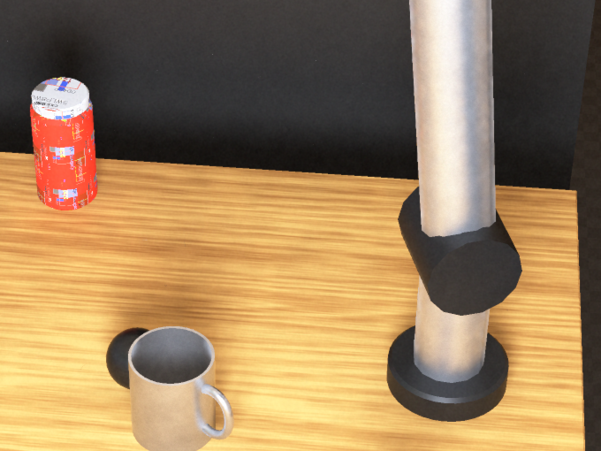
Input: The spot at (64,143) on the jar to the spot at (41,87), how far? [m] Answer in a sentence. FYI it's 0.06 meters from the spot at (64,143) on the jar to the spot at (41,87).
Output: The spot at (64,143) on the jar and the spot at (41,87) are 0.06 meters apart.
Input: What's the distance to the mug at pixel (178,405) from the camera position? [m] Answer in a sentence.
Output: The scene depth at the mug at pixel (178,405) is 1.66 meters.
